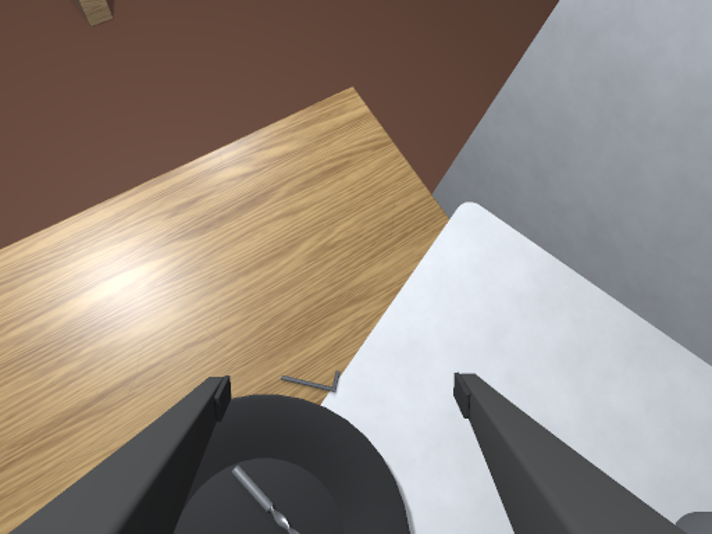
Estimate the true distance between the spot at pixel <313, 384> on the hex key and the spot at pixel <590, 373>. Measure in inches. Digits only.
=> 10.4
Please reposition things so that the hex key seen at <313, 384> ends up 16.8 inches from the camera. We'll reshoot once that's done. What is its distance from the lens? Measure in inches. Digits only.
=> 17.1
